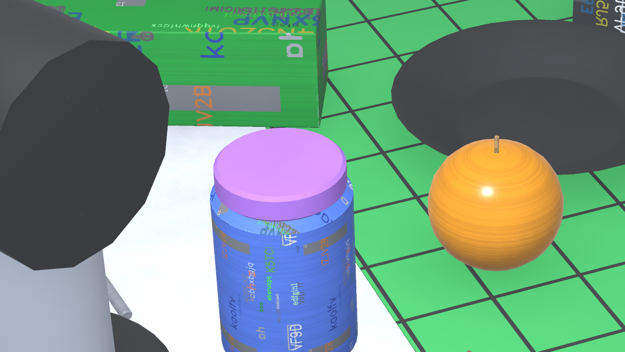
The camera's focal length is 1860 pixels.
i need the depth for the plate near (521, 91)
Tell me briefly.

Maybe 1208 millimeters.

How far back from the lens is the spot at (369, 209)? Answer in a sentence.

That's 1110 millimeters.

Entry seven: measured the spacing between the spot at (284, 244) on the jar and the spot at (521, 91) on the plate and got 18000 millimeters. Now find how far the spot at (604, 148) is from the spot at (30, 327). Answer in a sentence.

That's roughly 433 millimeters.

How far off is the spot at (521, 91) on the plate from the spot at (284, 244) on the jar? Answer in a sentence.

That 18000 millimeters doesn't fit this picture. I'd estimate 331 millimeters.

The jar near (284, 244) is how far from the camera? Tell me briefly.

Close to 927 millimeters.

